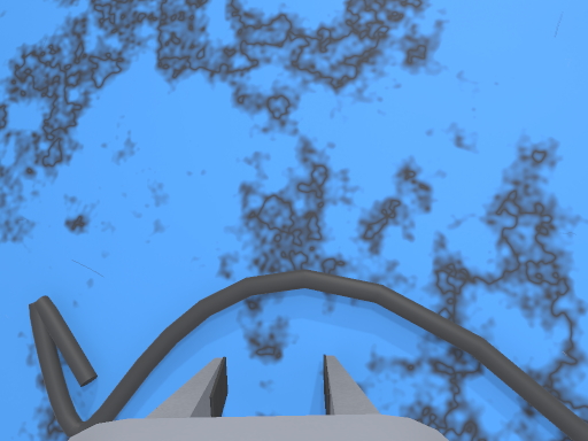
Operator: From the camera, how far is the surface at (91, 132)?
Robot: Roughly 17.6 centimeters.
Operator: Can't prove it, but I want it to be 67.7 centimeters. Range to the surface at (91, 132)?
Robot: Roughly 17.6 centimeters.
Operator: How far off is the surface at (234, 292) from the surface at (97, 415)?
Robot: Roughly 5.8 centimeters.
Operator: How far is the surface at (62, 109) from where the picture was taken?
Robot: Roughly 17.9 centimeters.
